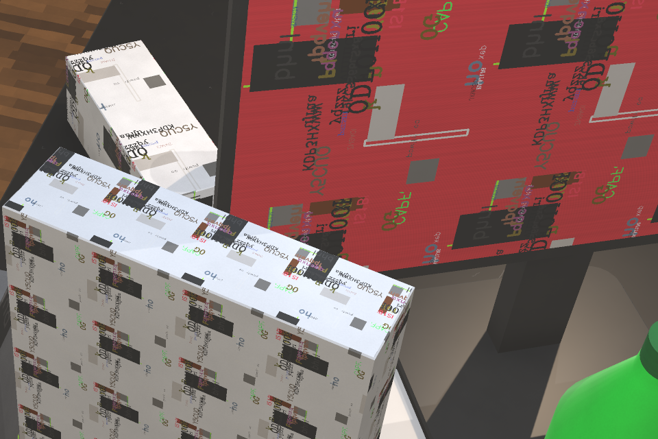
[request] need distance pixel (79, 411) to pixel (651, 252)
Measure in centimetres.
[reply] 60.5 cm
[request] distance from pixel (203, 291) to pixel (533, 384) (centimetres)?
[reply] 45.6 cm
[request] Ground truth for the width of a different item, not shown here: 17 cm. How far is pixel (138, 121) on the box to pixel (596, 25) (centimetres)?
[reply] 43.6 cm
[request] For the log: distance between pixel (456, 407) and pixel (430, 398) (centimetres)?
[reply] 2.1 cm
